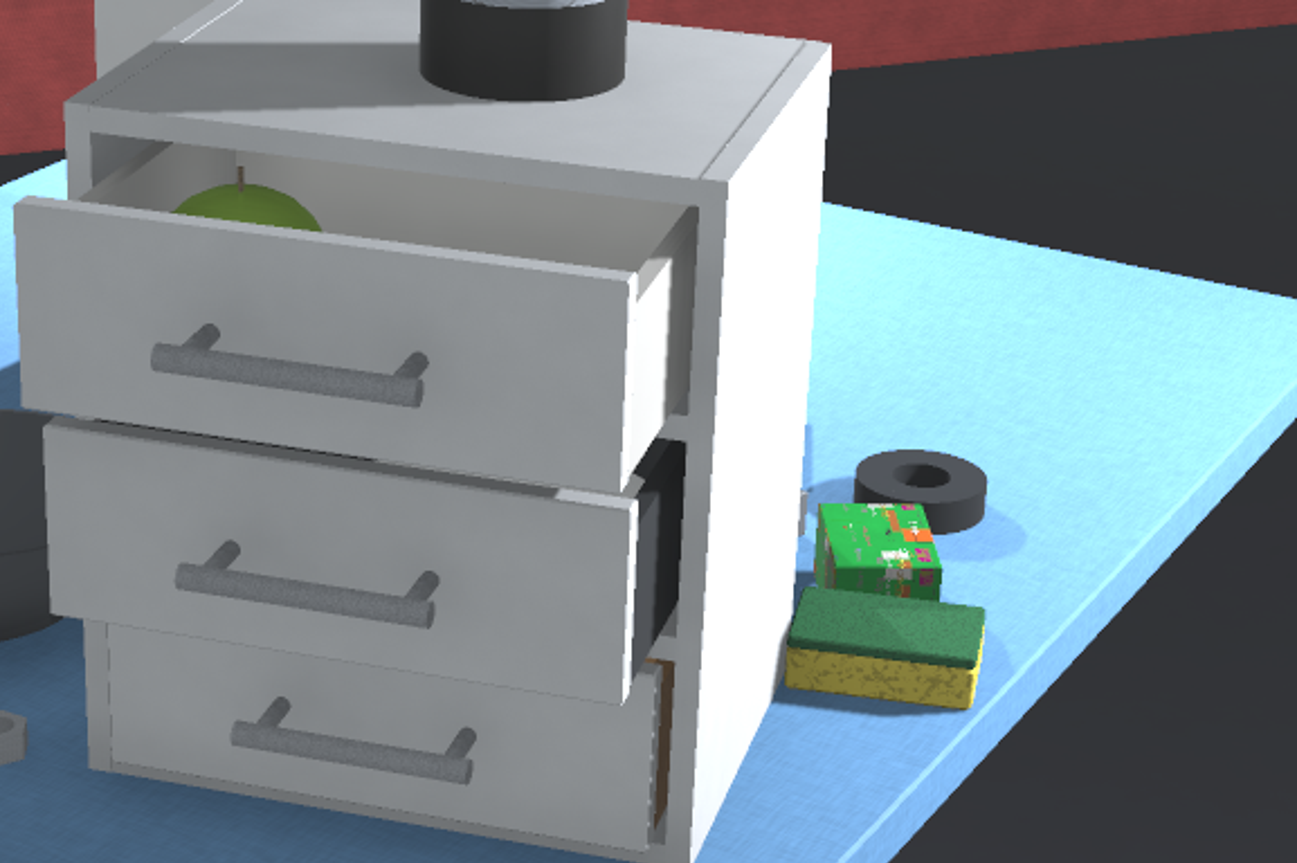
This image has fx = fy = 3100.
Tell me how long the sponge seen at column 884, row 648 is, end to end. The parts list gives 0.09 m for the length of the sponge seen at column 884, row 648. According to the information above, 0.09 m.
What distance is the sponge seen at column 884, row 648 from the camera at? The depth is 1.47 m.
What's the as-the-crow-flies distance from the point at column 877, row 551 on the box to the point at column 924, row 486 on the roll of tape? Straight line: 0.17 m.
